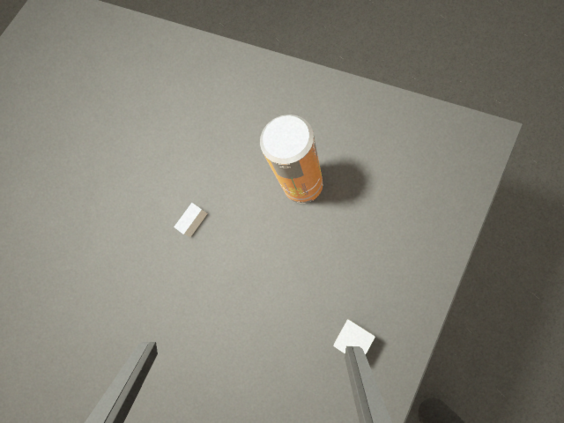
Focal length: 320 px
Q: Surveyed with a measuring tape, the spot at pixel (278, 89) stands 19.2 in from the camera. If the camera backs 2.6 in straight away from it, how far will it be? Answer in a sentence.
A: That comes to 21.8 in.
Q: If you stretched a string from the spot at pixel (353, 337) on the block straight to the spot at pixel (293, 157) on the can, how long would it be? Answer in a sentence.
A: I get 7.9 in.
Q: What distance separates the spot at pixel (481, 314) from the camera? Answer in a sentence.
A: It's 36.9 in away.
